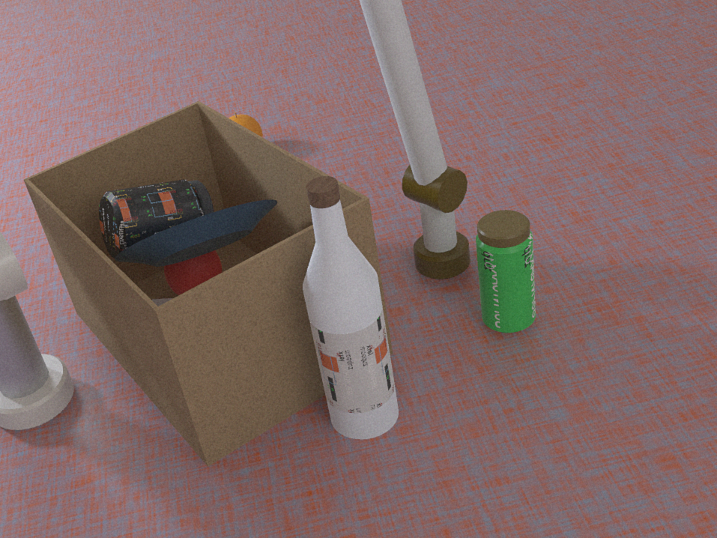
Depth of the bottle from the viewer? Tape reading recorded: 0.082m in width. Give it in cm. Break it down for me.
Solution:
True size = 8.2 cm (as stated)
Opposite edges: (308, 314), (380, 300)
Apparent size = √((380 − 308)² + (314 − 300)²) = 73 px
Focal length ≈ 930 px
Depth = focal length × true size / apparent size = 930 × 8.2 / 73 = 104.5 cm
